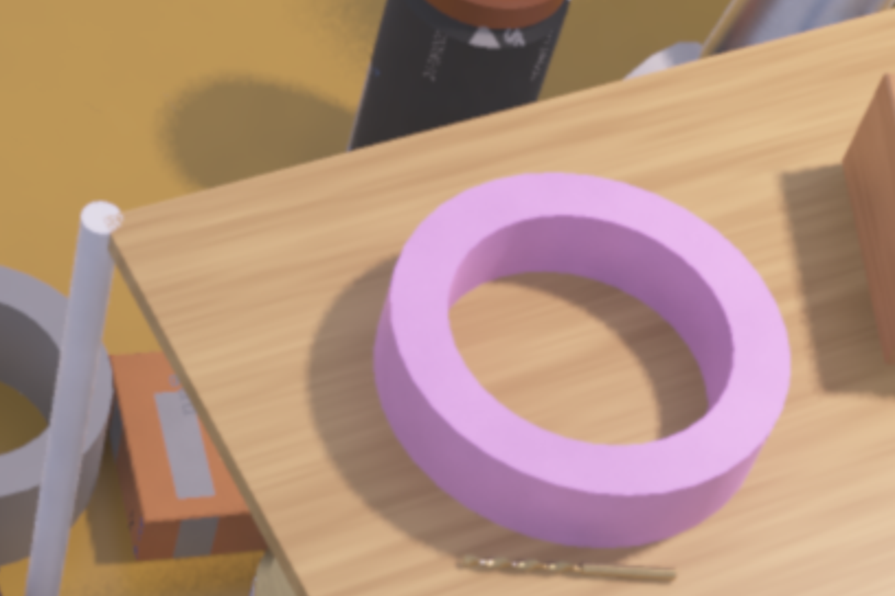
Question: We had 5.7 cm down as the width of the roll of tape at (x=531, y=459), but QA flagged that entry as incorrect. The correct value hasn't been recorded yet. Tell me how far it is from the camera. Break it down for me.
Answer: Actual span ≈ 10.3 cm
Opposite edges: (396, 269), (759, 451)
Span in the image = √((759 - 396)² + (451 - 269)²) = 406 px
Focal length ≈ 2650 px
Depth = focal length × actual span / span in the image = 2650 × 10.3 / 406 = 67.2 cm
